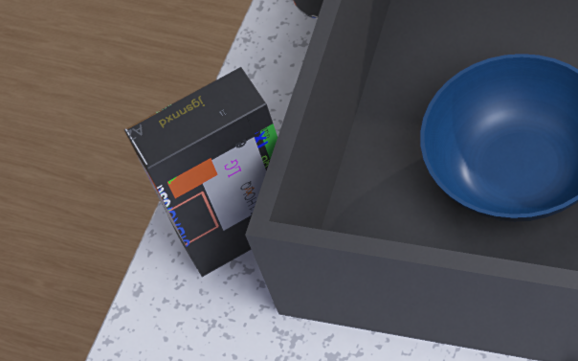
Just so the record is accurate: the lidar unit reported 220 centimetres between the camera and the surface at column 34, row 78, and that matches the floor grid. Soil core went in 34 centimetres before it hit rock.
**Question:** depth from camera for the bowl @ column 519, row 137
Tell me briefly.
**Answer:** The camera is 103.9 centimetres from the bowl @ column 519, row 137.

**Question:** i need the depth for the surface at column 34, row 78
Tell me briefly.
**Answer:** According to the information above, 220 centimetres.

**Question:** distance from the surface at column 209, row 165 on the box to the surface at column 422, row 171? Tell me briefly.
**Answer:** I get 19.1 centimetres.

